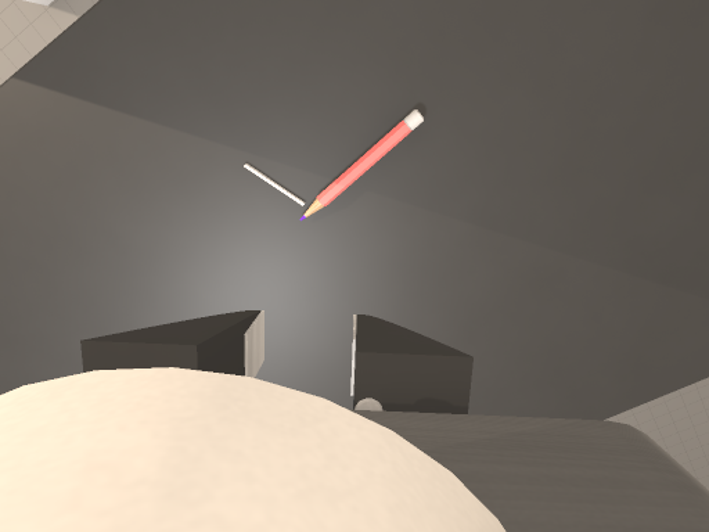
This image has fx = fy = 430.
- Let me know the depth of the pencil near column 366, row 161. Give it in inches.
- Roughly 11.9 in.
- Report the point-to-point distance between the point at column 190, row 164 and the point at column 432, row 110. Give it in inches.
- Looks like 7 in.
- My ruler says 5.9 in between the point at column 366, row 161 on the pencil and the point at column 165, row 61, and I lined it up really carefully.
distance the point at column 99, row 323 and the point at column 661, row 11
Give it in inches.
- I get 18.7 in.
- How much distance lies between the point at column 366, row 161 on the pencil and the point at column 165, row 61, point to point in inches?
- 5.9 in
